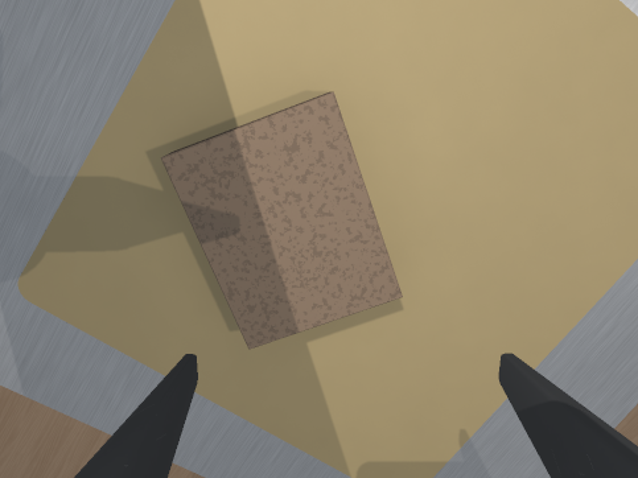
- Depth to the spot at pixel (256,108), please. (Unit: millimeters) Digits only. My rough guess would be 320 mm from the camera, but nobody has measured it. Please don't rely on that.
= 257
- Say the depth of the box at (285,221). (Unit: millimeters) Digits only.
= 252
